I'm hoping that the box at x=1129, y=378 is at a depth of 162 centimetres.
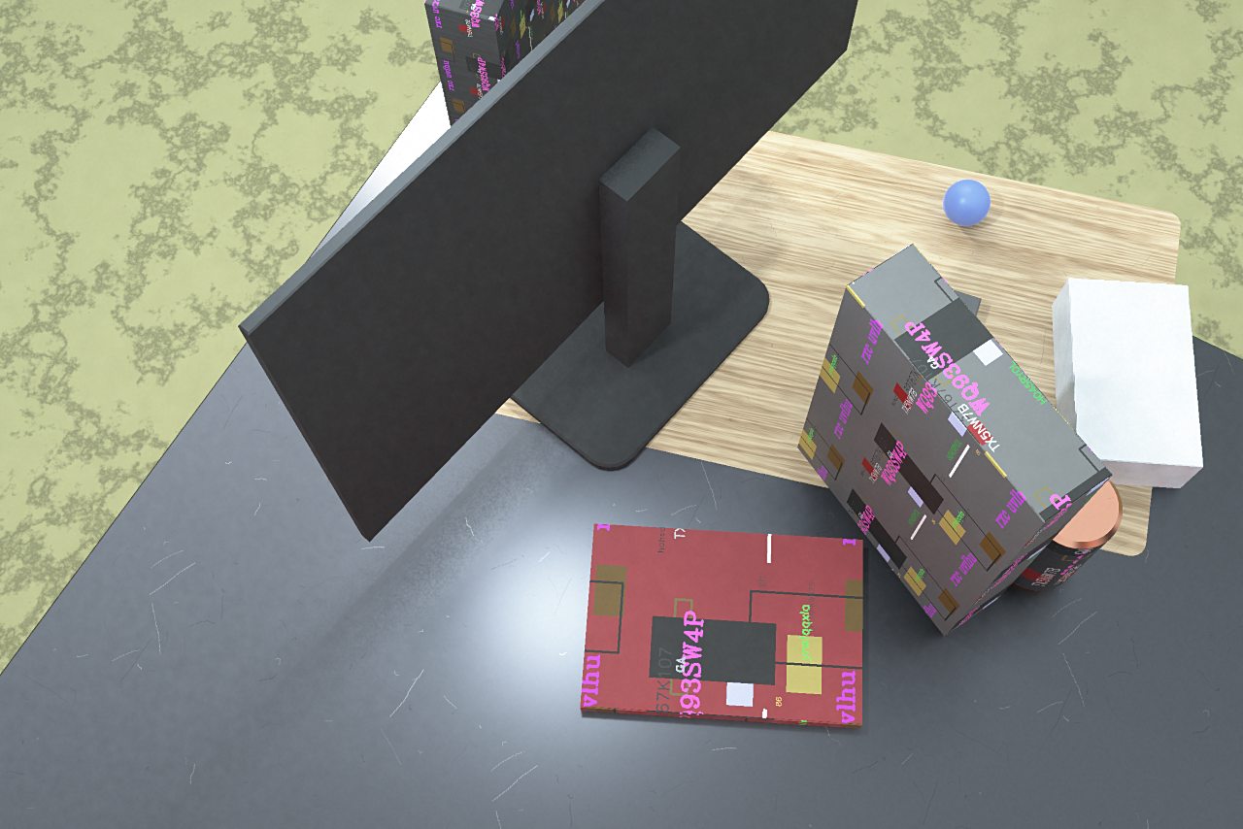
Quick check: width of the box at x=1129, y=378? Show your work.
Distance ≈ 114.5 cm
Edges: (1055, 388), (1195, 376)
Apparent span = √((1195 - 1055)² + (388 - 376)²) = 141 px
Focal length ≈ 1420 px
Real span = distance · apparent span / focal length = 114.5 · 141 / 1420 = 11.4 cm
